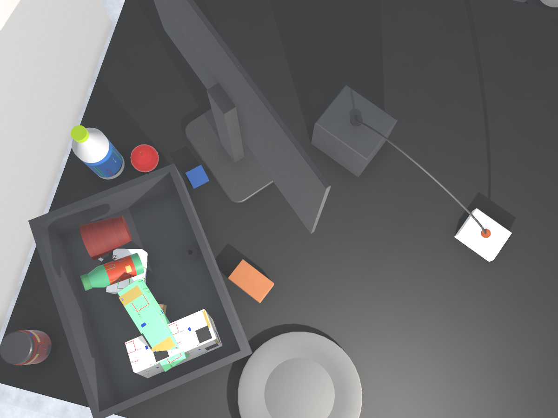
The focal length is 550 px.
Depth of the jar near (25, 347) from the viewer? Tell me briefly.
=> Estimated at 104.1 centimeters.
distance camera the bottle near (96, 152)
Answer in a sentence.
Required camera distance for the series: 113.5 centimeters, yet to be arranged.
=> Its depth is about 107.7 centimeters.
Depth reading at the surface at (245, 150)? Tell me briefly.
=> Roughly 122.3 centimeters.
